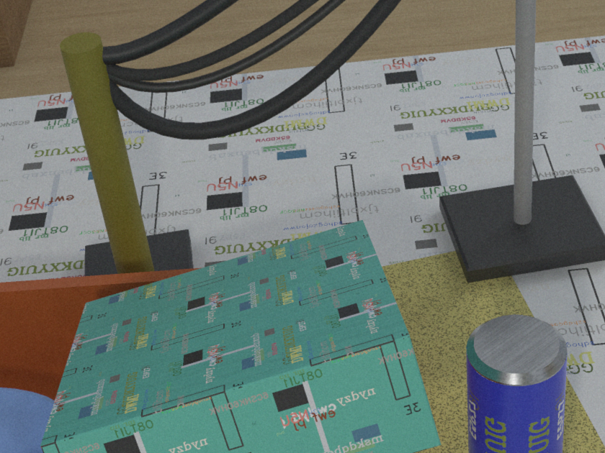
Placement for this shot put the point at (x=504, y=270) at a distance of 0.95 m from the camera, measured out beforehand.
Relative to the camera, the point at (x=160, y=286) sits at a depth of 0.799 m.
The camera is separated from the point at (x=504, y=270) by 0.95 m.
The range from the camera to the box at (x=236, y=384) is 0.611 m.
